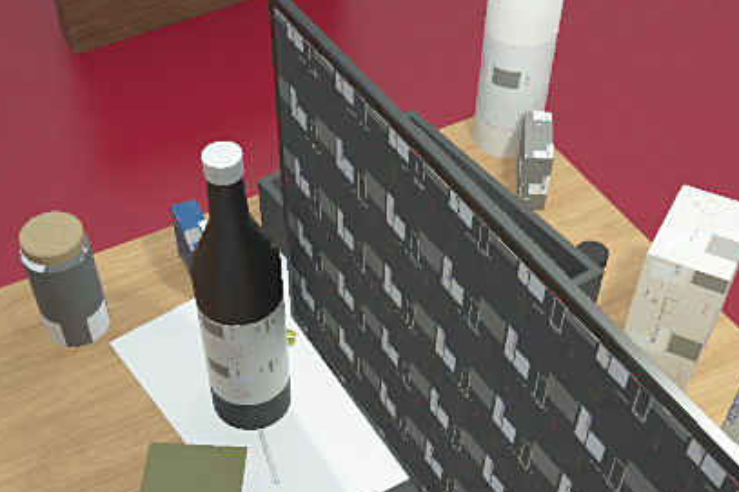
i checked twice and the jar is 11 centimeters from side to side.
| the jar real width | 11 centimeters |
